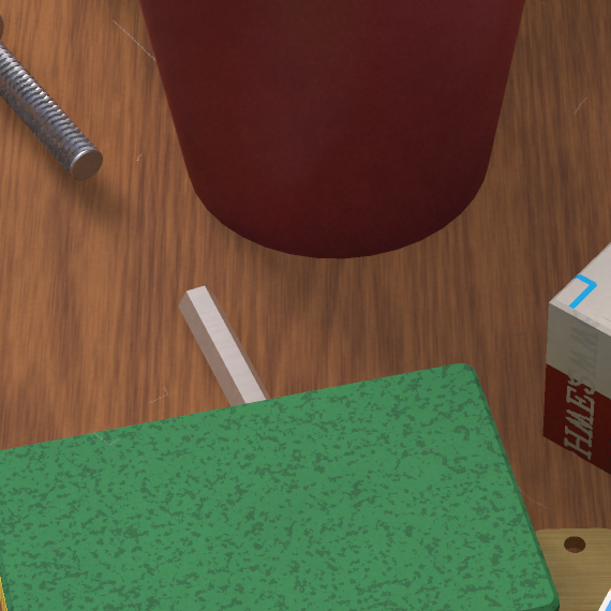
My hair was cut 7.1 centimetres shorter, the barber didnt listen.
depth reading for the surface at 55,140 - 62.5 centimetres
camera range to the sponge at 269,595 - 50.6 centimetres
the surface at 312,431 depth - 53.1 centimetres
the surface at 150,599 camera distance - 50.6 centimetres
